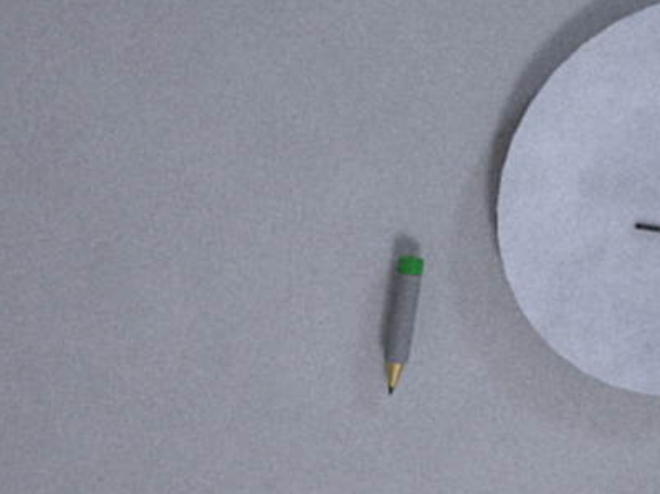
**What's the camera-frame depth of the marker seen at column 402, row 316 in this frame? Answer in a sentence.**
The camera is 16.5 in from the marker seen at column 402, row 316.

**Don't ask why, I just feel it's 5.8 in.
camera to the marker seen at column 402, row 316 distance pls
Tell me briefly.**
It's 16.5 in away.

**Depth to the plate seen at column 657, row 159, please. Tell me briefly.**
Around 15.9 in.

